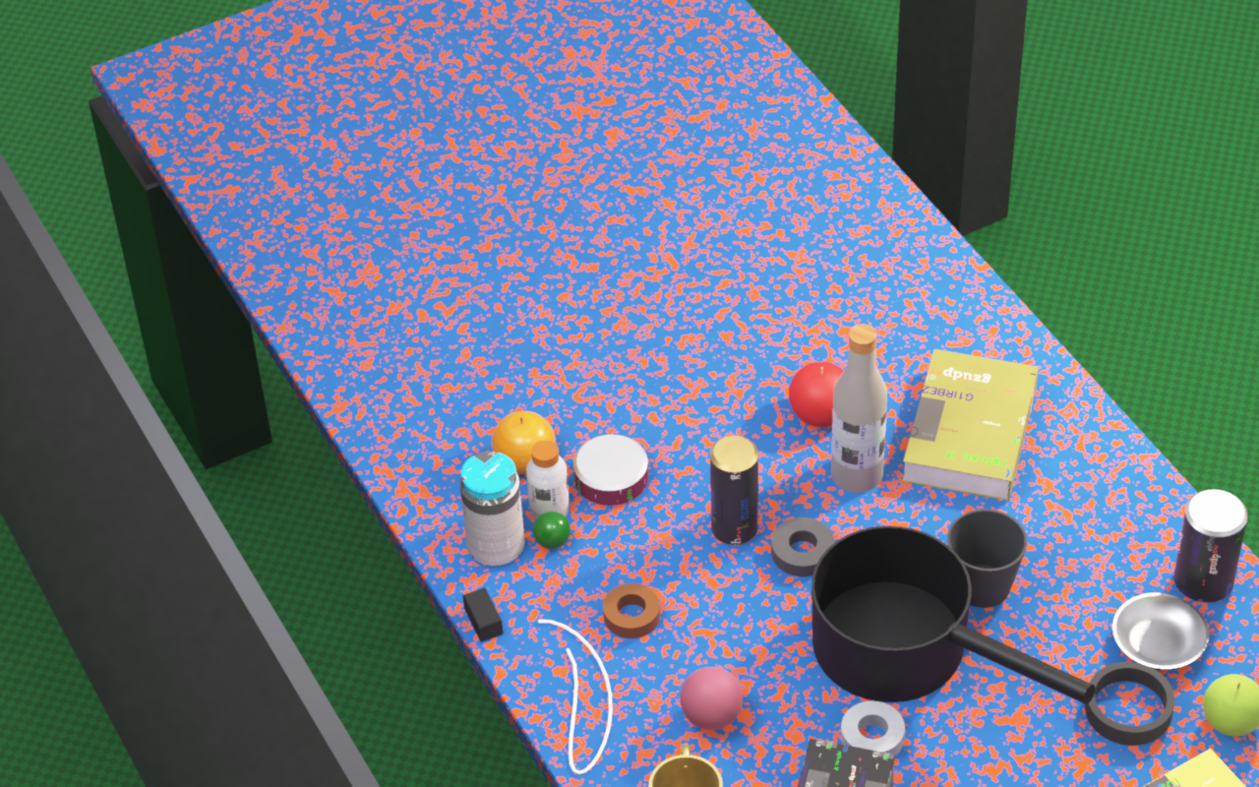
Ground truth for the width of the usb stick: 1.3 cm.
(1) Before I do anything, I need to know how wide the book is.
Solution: around 13 cm
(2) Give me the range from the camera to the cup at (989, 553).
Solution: around 317 cm
